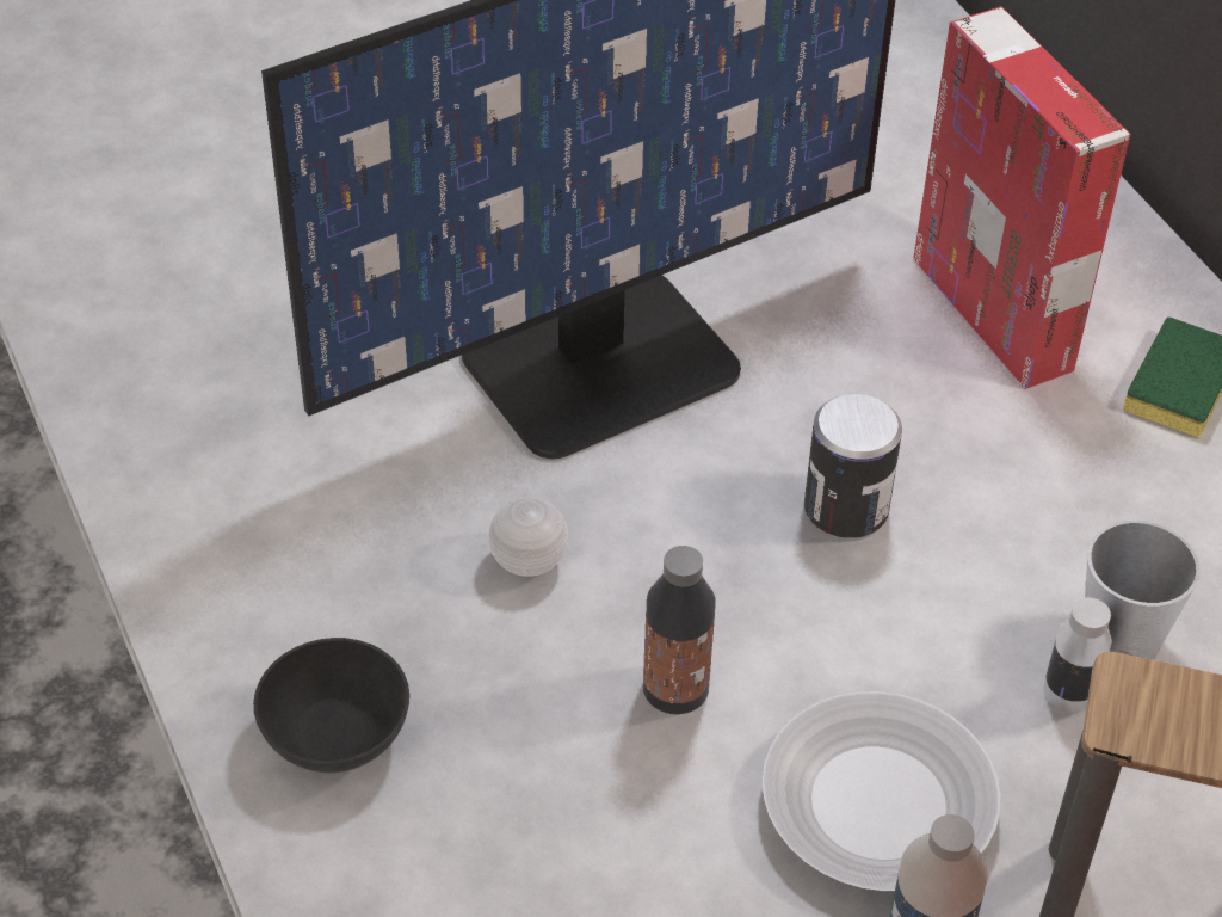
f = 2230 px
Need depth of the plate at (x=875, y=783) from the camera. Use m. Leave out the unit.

1.74

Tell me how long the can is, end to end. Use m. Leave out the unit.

0.13

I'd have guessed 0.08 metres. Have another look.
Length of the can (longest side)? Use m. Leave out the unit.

0.13

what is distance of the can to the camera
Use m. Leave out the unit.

1.84

